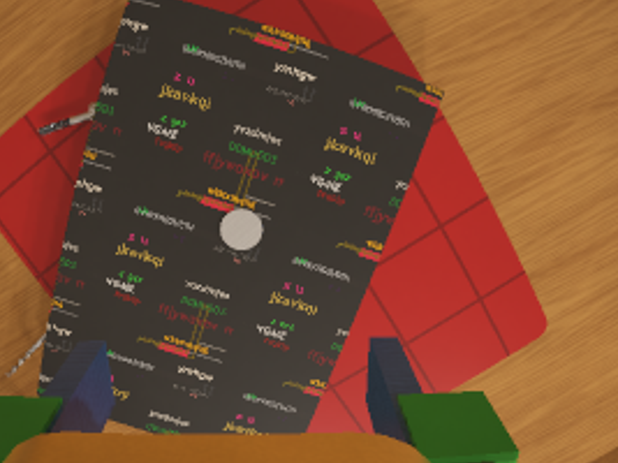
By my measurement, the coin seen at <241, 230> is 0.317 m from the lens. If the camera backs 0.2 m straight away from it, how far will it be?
0.517 m

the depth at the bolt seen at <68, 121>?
0.325 m

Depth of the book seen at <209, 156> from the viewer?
0.308 m

